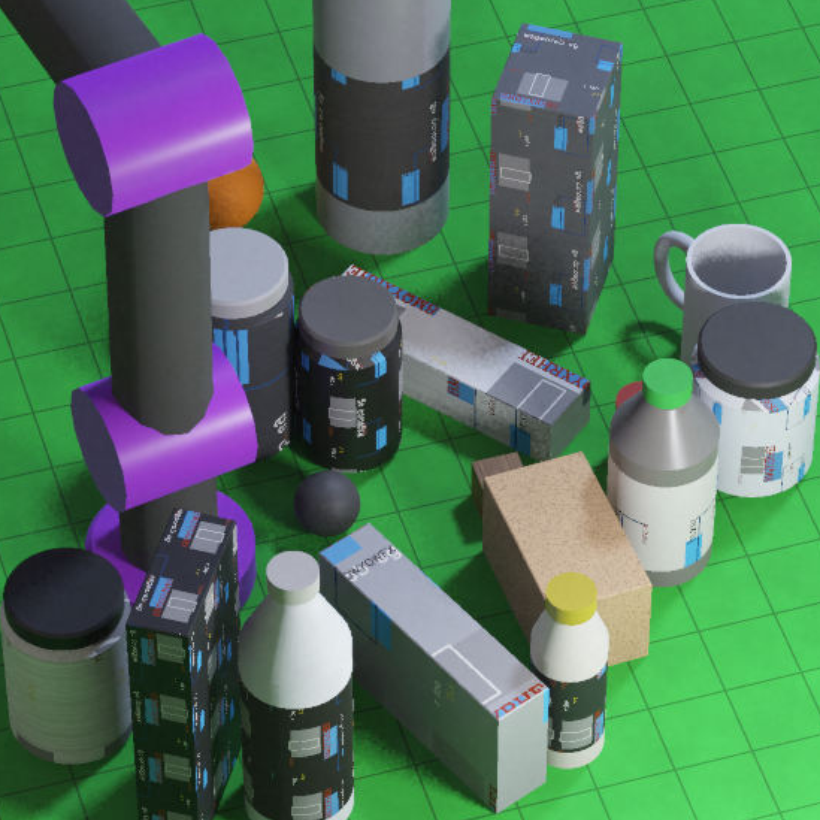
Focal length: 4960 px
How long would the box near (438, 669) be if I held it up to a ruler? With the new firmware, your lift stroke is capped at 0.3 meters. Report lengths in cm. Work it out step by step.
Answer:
Depth ≈ 296.2 cm
Edge pixels: (318, 558), (546, 773)
Size in pixels = √((546 - 318)² + (773 - 558)²) = 313 px
True size = depth · size in pixels / focal length = 296.2 · 313 / 4960 = 18.7 cm
